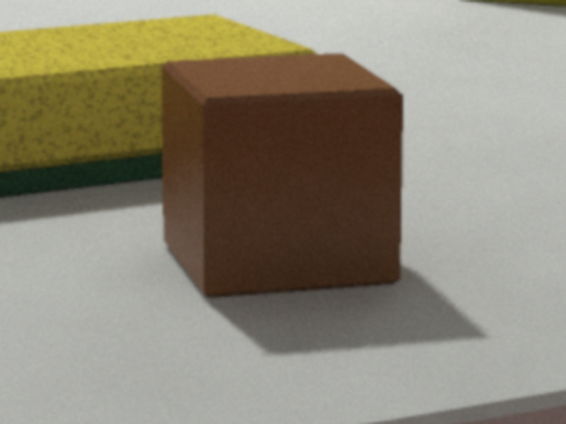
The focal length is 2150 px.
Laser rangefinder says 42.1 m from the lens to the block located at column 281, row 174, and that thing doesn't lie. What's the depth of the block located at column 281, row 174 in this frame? About 42.1 cm, going by the photo. Is 42.1 m a typo?
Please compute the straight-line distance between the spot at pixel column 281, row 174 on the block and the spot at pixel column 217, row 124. 1.7 cm
